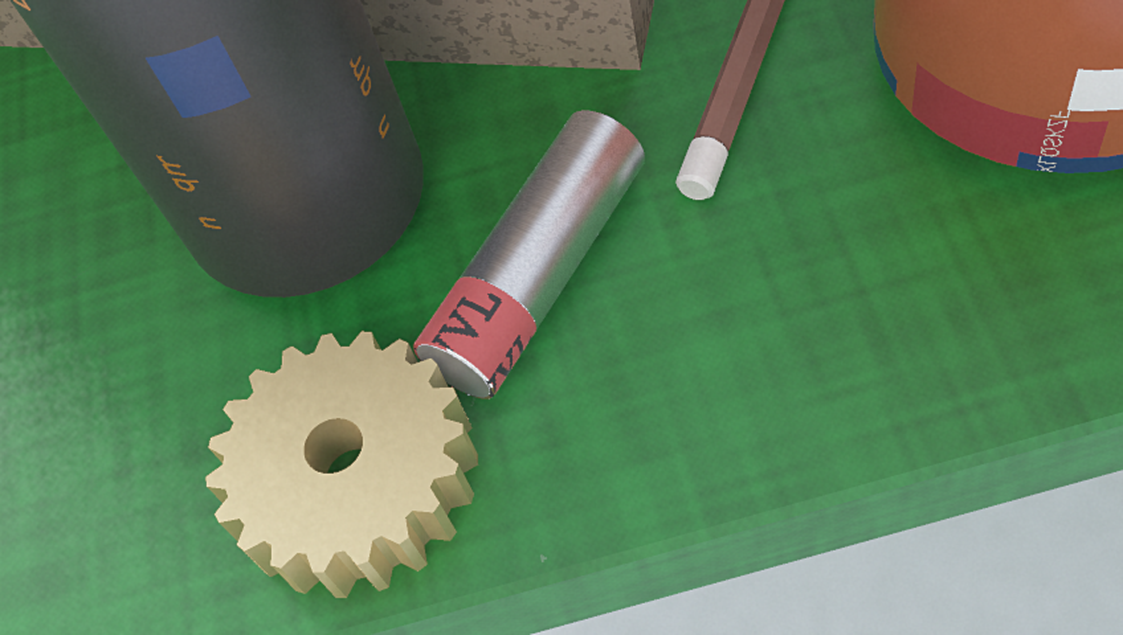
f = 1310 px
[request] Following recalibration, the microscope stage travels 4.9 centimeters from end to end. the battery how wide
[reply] 2 centimeters
